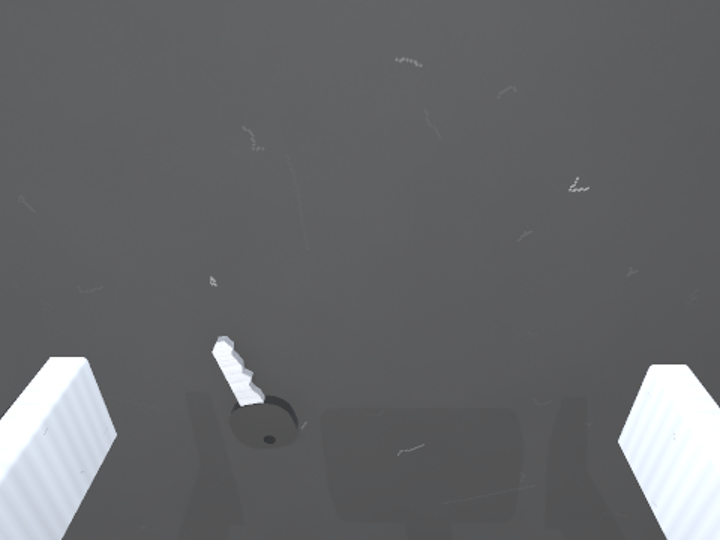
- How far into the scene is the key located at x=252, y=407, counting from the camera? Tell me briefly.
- Its depth is about 15.1 centimetres.
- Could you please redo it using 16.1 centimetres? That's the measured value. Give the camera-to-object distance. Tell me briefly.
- 16.1 centimetres, as you mentioned.
